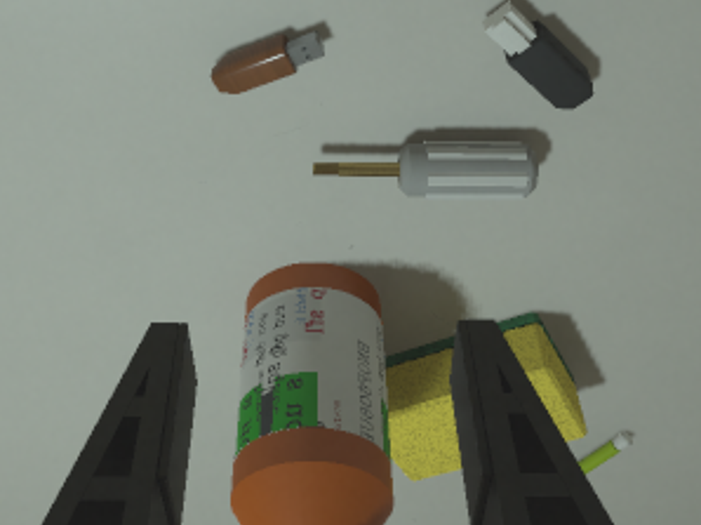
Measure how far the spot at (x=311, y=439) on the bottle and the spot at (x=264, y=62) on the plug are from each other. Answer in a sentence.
The spot at (x=311, y=439) on the bottle and the spot at (x=264, y=62) on the plug are 0.143 m apart.
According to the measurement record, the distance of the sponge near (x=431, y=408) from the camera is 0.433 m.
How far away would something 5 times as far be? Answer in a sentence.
Going by the figure you gave, it's 2.165 m.
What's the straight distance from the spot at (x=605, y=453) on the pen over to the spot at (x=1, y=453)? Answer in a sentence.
Measured in 3D, the distance from the spot at (x=605, y=453) on the pen to the spot at (x=1, y=453) is 0.342 m.
